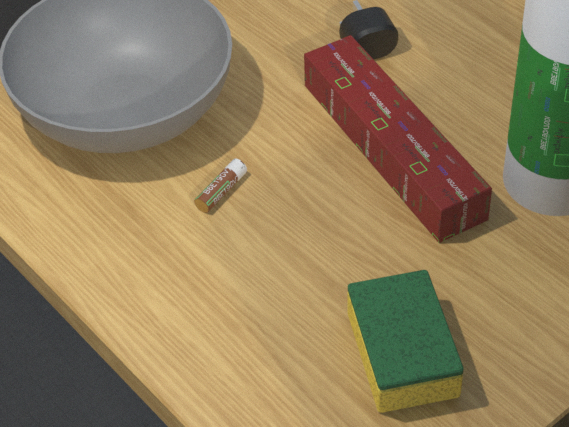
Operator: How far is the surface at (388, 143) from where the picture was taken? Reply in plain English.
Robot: The surface at (388, 143) is at a depth of 101.5 cm.
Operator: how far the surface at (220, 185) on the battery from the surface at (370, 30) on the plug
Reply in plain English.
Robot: The segment joining the surface at (220, 185) on the battery and the surface at (370, 30) on the plug has a length of 19.5 cm.
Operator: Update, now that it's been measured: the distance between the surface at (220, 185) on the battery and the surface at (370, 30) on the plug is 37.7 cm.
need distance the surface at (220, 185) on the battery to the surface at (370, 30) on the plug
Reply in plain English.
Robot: Between the surface at (220, 185) on the battery and the surface at (370, 30) on the plug, the distance is 37.7 cm.
